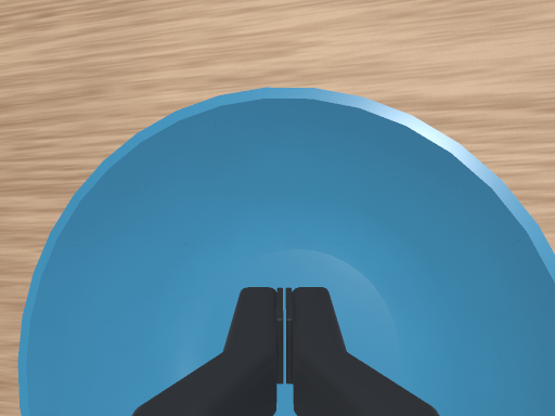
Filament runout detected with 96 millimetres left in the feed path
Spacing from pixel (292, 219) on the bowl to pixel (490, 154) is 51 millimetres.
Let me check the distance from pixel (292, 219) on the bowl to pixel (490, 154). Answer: No need to estimate: it's 51 millimetres.
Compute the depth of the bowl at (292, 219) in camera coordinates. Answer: It's 136 millimetres away.
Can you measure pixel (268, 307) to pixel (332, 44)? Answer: Straight line: 75 millimetres.
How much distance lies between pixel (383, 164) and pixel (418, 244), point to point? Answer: It comes to 21 millimetres.
